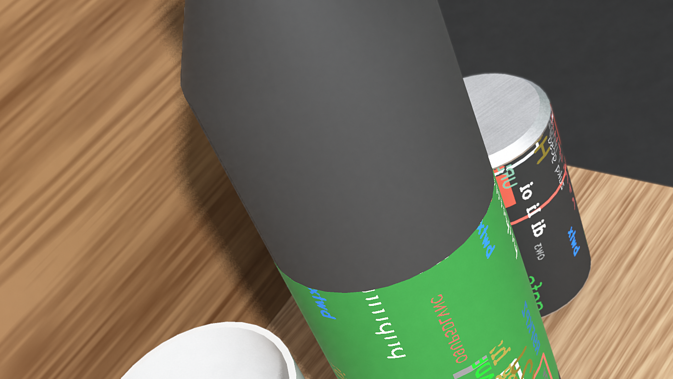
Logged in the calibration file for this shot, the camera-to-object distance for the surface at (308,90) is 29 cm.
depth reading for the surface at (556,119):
210 cm.
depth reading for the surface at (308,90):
29 cm.
